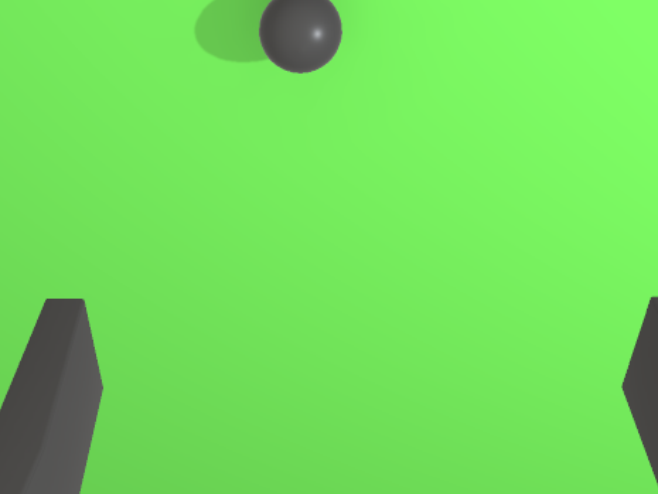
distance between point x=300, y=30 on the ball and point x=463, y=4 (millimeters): 56
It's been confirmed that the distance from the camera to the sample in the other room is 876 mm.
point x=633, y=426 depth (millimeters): 411
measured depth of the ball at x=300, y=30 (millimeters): 255
